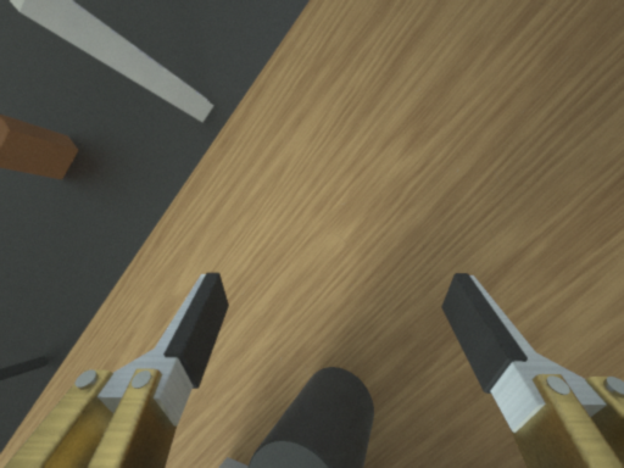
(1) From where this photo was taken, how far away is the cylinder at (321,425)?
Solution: 0.106 metres
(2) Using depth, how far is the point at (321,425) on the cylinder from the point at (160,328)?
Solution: 0.163 metres
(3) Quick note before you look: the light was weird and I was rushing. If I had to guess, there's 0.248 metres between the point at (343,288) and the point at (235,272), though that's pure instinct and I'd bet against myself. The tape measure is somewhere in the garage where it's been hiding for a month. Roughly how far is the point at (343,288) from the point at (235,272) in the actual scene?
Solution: 0.079 metres
